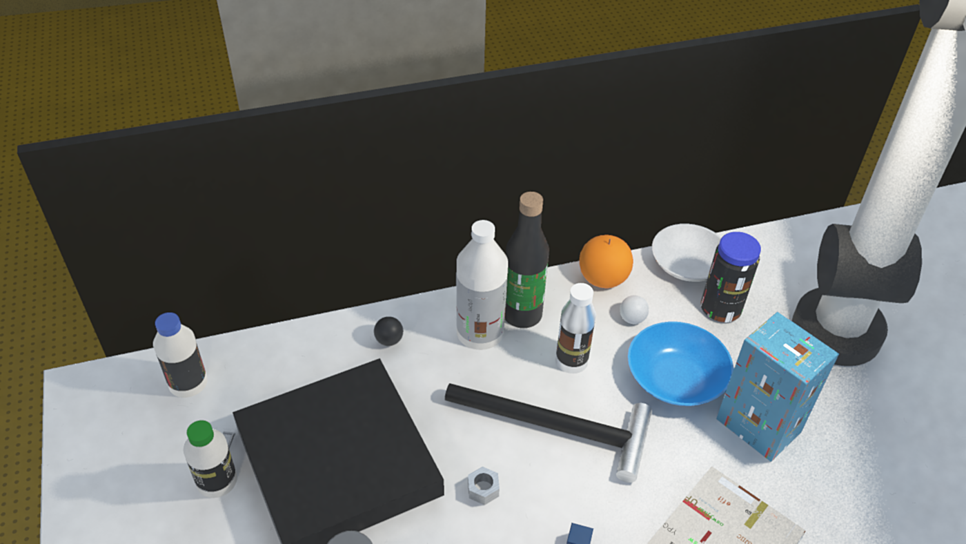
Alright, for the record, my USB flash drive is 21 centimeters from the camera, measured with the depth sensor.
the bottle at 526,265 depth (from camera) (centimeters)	131
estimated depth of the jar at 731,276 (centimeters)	134
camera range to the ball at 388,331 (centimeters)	135
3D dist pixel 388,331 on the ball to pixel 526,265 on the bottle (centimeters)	22
